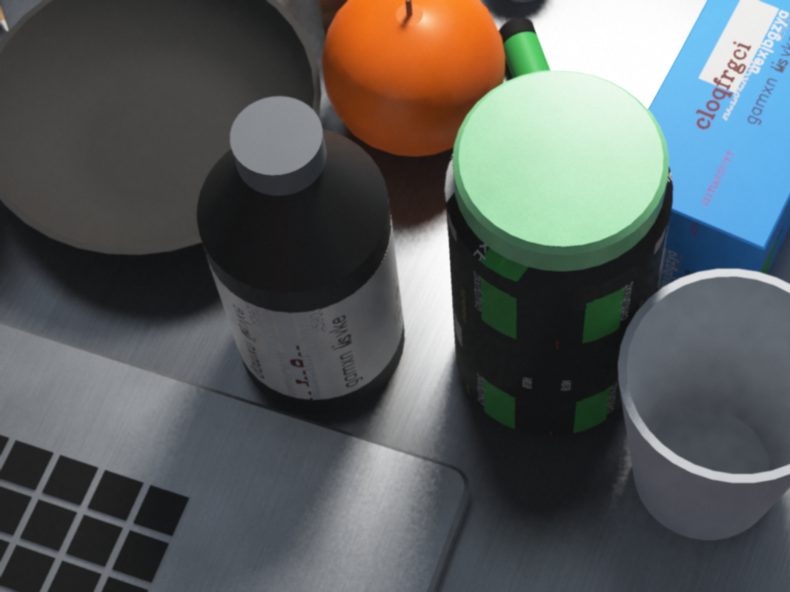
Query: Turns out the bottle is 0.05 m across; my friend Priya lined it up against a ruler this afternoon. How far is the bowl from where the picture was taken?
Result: 0.548 m
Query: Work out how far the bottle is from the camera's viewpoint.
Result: 0.425 m
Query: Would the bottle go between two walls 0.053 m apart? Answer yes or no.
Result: Yes
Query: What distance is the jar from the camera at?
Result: 0.395 m
